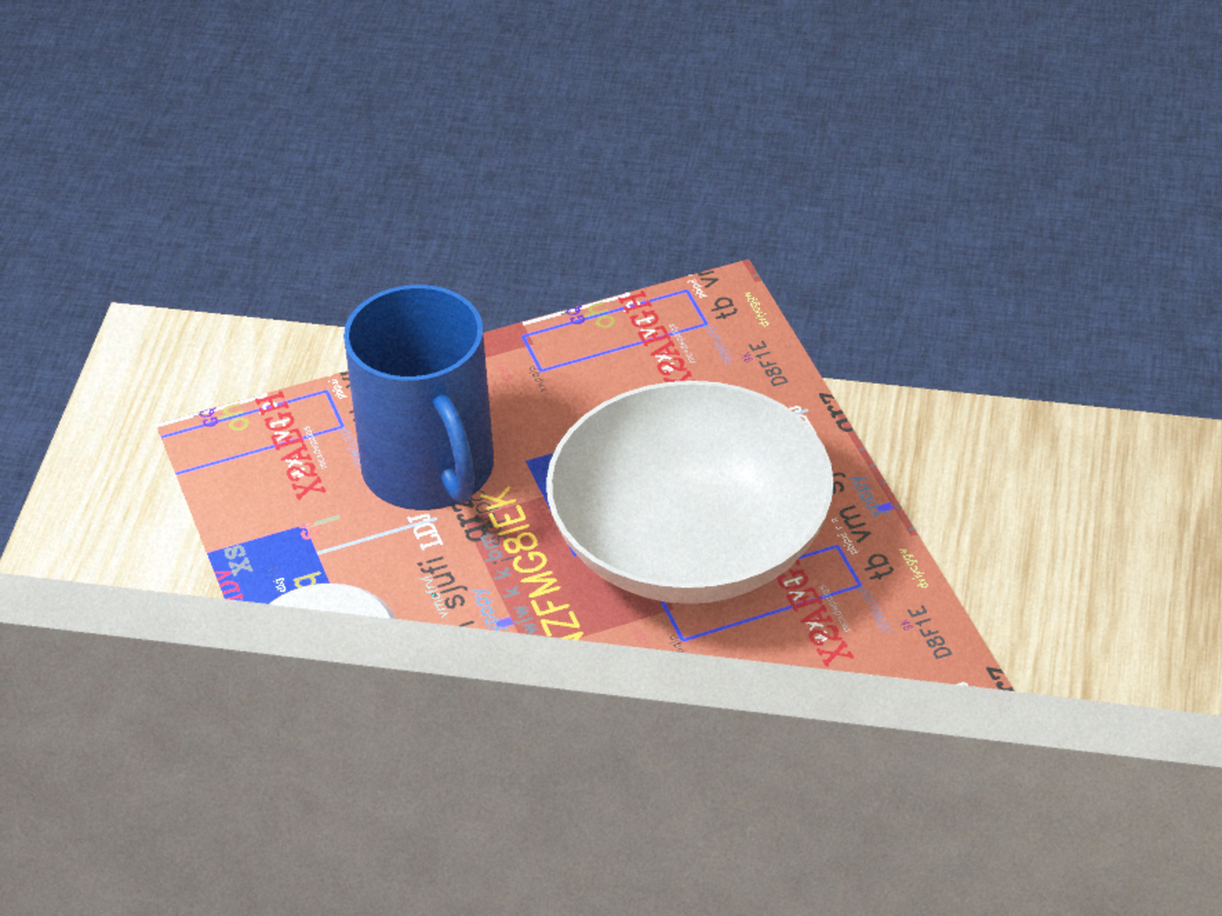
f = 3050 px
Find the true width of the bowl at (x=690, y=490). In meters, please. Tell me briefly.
Looks like 0.16 metres.
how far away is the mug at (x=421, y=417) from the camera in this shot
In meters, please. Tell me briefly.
Looks like 1.74 metres.
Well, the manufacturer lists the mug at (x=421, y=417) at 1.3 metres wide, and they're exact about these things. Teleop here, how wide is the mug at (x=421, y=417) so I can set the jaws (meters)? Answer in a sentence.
About 0.08 metres, going by the photo. Is 1.3 metres a typo?
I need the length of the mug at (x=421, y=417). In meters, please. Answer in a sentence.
I make the mug at (x=421, y=417) about 0.13 metres.
